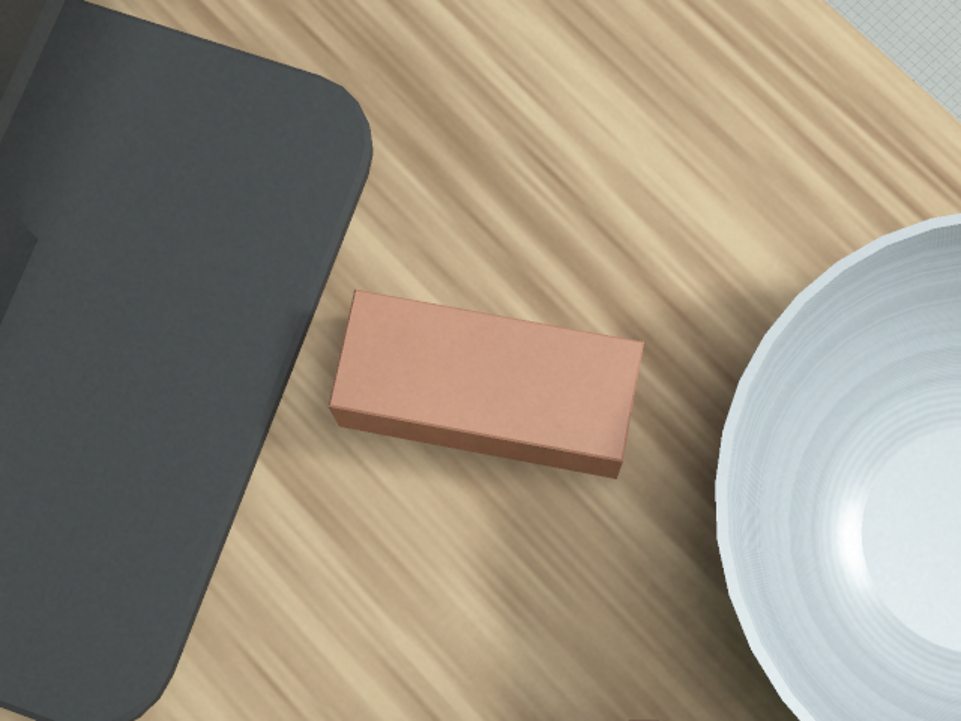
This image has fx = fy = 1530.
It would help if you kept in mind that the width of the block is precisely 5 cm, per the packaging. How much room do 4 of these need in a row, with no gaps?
20 cm.
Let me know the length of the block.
10 cm.
